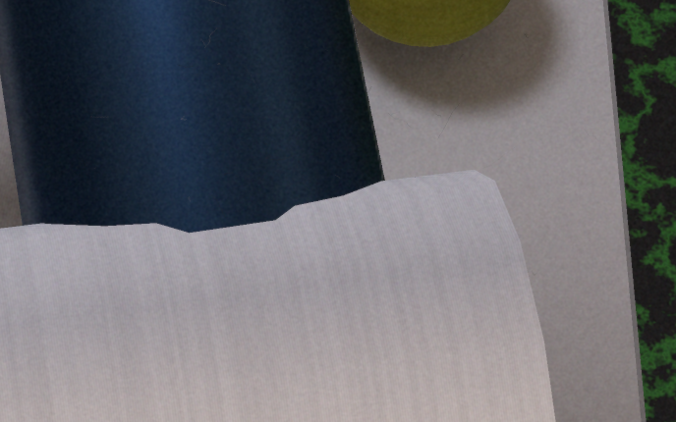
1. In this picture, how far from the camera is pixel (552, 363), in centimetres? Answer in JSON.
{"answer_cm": 101.4}
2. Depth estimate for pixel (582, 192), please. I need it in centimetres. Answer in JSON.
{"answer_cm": 104.9}
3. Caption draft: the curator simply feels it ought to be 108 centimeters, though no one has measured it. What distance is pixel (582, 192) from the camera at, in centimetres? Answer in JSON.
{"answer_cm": 104.9}
